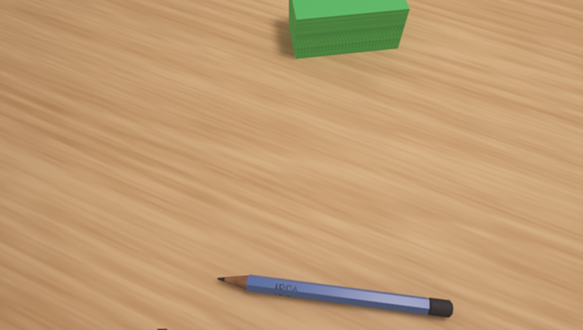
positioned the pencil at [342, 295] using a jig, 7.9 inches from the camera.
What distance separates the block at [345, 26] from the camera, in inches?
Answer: 10.3 inches
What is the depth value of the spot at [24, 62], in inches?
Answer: 10.8 inches
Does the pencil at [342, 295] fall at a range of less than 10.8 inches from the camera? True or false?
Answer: True
